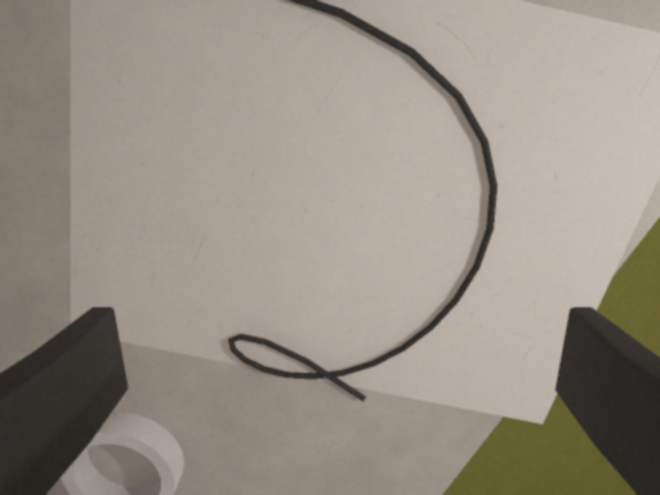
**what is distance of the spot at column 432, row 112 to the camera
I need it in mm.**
301 millimetres

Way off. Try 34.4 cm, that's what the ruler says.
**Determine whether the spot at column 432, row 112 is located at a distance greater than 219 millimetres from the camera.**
Yes

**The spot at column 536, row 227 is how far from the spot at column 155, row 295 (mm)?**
328 millimetres

